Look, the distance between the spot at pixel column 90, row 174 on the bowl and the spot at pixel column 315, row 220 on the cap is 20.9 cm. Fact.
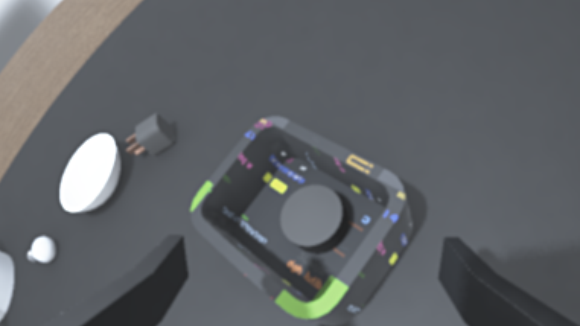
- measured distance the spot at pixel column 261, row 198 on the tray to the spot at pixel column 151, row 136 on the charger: 9.6 cm
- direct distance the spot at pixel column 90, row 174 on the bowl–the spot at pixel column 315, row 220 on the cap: 20.9 cm
